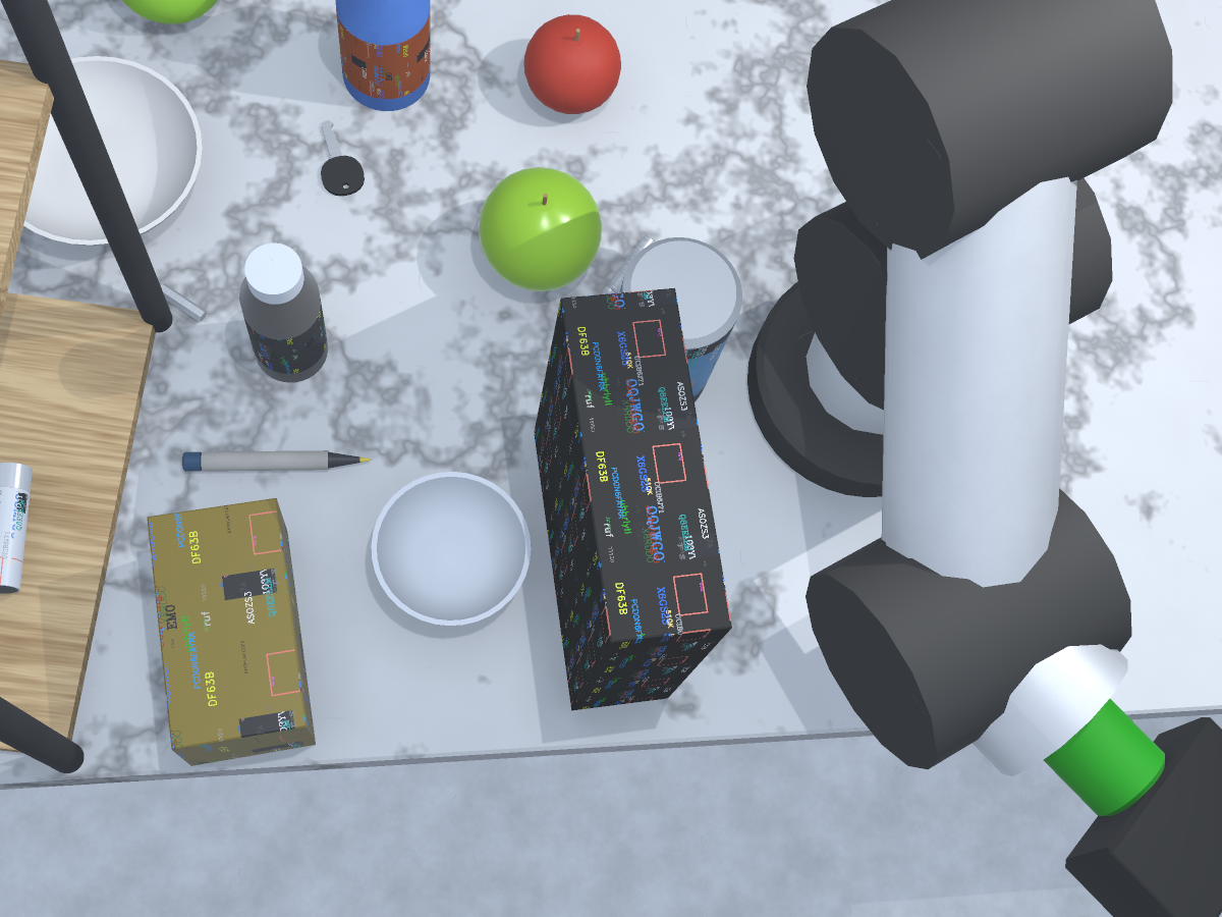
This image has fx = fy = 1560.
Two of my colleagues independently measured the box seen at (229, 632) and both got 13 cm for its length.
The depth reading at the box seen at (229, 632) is 79 cm.
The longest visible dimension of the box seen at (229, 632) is 13 cm.
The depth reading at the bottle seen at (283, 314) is 82 cm.
